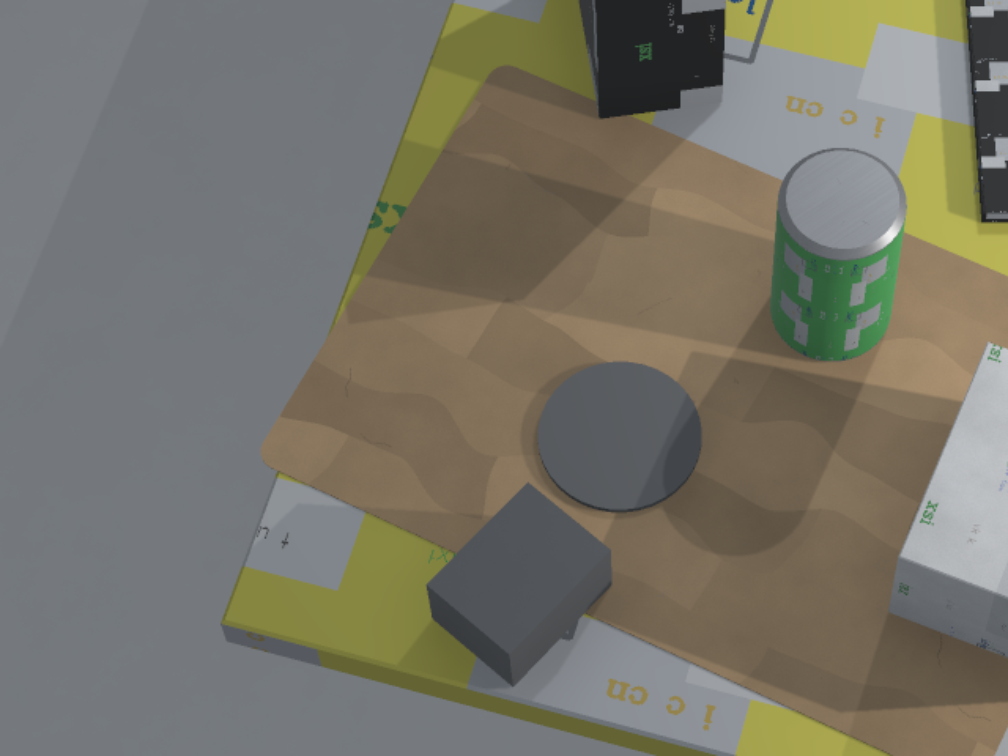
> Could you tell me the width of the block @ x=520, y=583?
0.09 metres
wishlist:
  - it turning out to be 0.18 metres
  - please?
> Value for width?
0.09 metres
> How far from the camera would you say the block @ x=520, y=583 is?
1.51 metres
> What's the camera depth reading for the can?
1.51 metres
